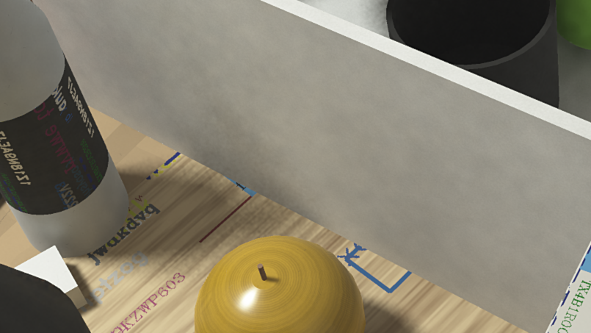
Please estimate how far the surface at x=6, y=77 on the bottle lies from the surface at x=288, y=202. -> 172mm
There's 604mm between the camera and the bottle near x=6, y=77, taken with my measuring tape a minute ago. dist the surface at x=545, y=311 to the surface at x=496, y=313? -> 38mm
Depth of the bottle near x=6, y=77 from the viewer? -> 604mm
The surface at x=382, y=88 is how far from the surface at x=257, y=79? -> 86mm
